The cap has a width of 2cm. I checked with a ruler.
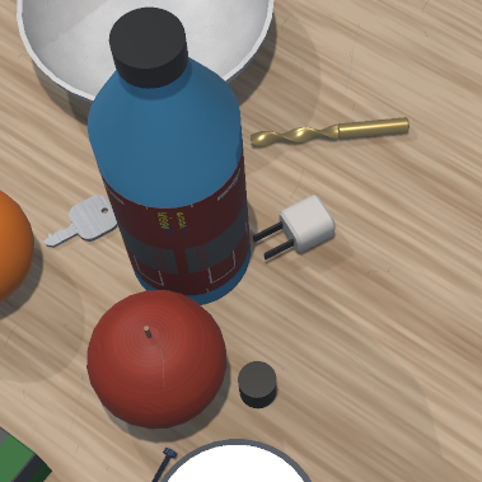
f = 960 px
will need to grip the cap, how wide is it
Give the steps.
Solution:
True span ≈ 2.0 cm (given)
There's nothing to calculate: the width is 2.0 cm.
